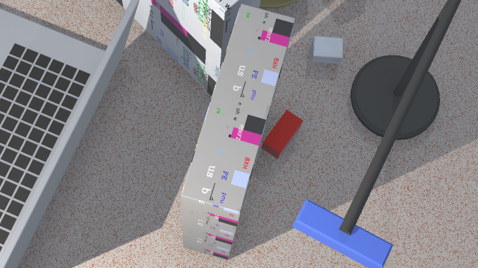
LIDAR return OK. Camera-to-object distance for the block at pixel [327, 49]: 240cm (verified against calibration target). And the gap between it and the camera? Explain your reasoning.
Depth ≈ 240.0 cm, as given
No estimate is needed, so the answer is 240.0 cm.
